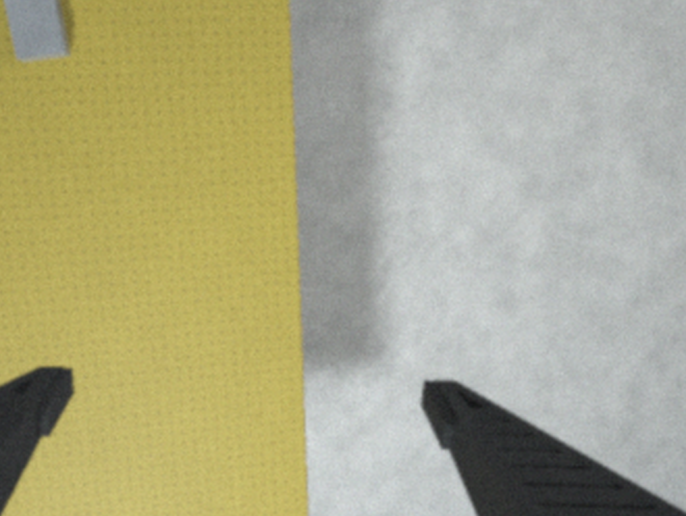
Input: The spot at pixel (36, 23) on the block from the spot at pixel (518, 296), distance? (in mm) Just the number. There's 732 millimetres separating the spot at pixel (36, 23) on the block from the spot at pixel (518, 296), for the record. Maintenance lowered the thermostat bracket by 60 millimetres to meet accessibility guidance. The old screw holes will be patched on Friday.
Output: 732
